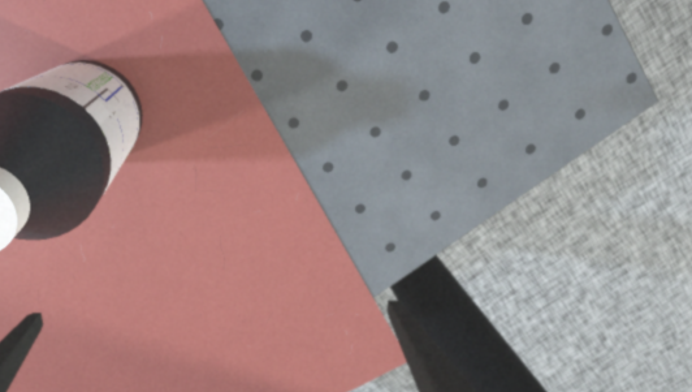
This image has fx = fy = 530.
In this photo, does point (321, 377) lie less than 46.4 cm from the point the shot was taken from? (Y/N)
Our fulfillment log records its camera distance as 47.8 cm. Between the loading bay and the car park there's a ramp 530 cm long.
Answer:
N
